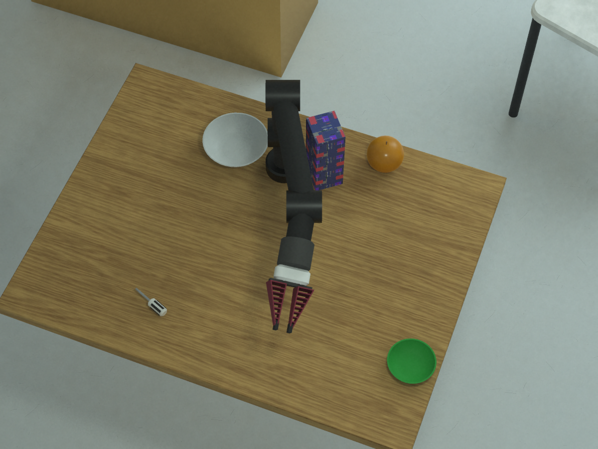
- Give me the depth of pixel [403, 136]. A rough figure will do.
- approximately 3.5 m
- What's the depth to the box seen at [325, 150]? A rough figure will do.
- approximately 2.6 m
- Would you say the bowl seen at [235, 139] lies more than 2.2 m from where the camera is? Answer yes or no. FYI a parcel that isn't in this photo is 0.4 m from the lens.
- yes
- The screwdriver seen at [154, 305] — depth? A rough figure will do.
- approximately 2.5 m
